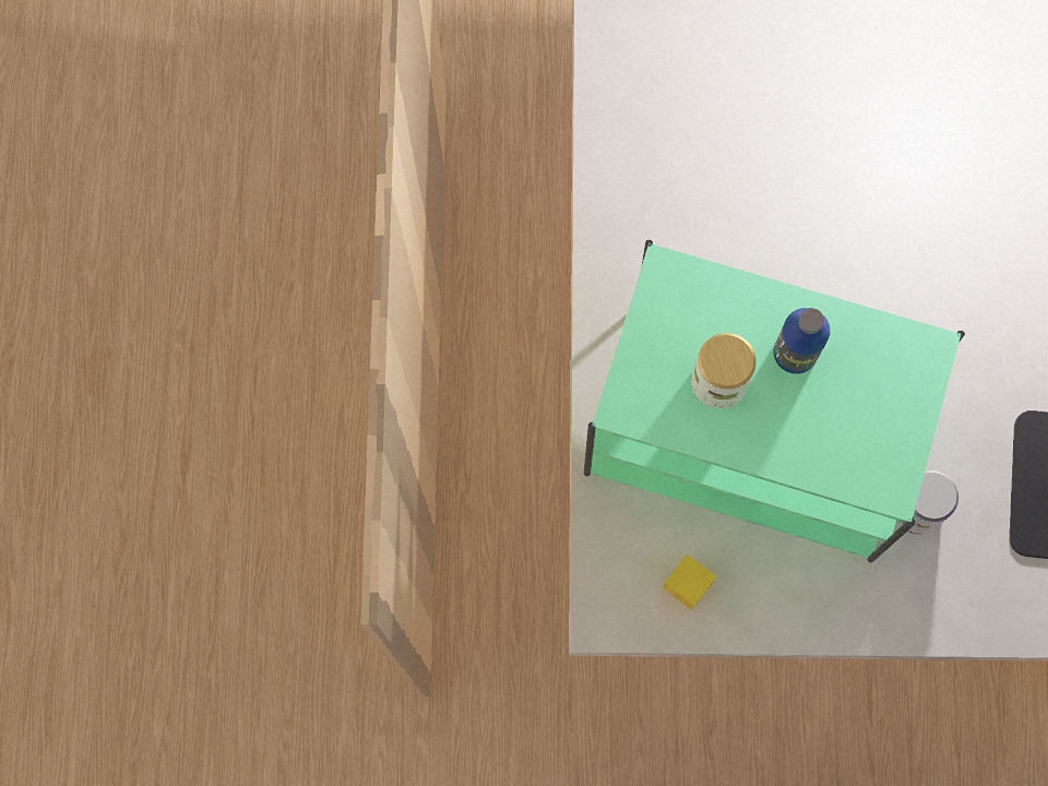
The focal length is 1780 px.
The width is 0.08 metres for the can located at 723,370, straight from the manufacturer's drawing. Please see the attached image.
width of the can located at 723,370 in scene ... 0.08 metres.
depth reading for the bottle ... 2.57 metres.
